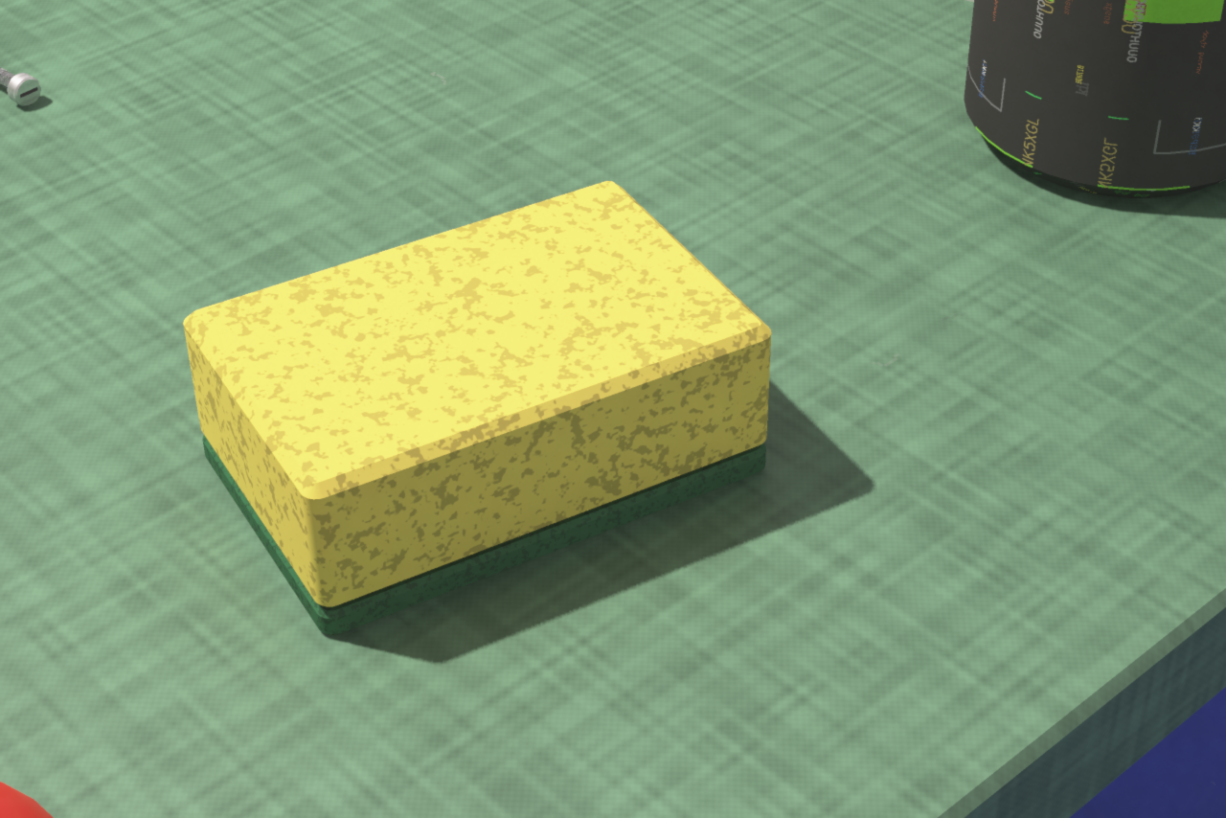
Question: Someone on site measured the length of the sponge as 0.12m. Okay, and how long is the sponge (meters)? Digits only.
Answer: 0.12

